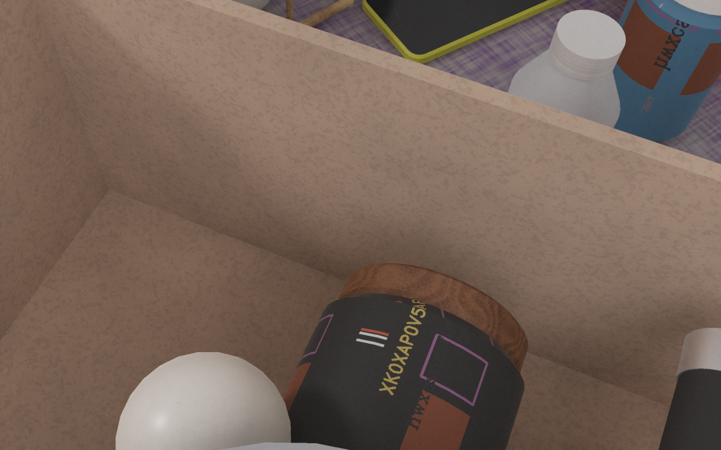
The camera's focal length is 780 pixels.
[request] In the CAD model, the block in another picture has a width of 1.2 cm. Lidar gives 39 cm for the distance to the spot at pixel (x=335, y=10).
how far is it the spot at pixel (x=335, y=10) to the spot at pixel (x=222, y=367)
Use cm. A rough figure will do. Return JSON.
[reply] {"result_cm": 25}
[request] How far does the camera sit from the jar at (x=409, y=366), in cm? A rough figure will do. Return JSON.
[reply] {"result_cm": 21}
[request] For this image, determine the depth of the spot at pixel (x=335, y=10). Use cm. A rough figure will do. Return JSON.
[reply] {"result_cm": 39}
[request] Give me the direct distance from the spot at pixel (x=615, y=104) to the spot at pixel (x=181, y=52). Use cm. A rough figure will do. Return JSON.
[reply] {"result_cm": 15}
